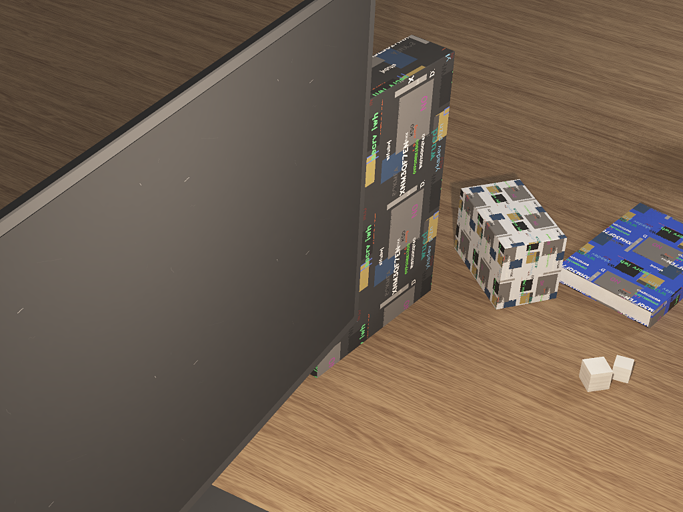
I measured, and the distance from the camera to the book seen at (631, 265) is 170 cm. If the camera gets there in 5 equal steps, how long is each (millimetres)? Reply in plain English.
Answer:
That comes to 340 mm.
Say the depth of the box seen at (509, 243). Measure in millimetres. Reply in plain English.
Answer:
The depth is 1598 mm.
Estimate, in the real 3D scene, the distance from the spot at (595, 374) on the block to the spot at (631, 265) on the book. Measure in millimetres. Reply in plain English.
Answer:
250 mm
